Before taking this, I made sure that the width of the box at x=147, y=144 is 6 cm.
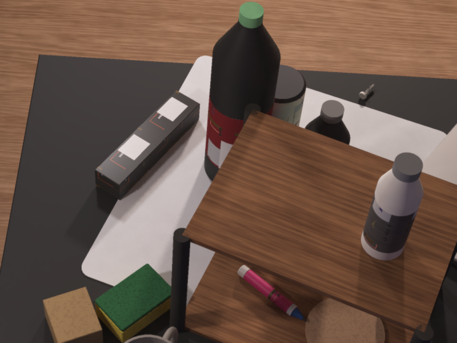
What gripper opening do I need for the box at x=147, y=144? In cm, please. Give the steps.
Real size = 6.0 cm, as given
There's nothing to calculate: the width is 6.0 cm.
